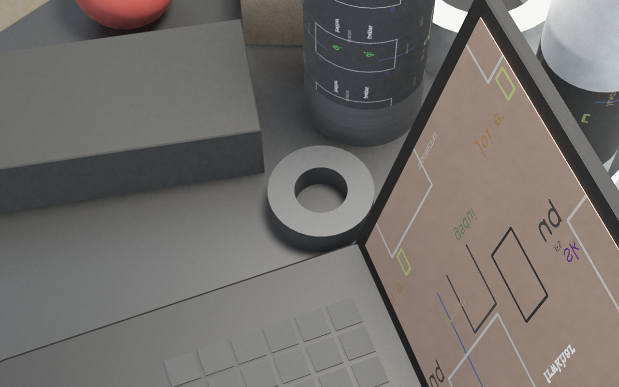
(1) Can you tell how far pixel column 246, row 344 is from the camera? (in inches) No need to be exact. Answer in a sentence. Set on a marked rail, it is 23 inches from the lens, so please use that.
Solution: That's 23 inches.
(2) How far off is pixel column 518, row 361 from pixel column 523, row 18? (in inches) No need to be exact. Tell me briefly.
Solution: Straight line: 10 inches.
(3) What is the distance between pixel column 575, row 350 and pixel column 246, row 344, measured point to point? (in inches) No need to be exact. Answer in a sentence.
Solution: I get 8 inches.
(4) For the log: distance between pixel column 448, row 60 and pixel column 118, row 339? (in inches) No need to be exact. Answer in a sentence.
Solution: It comes to 9 inches.
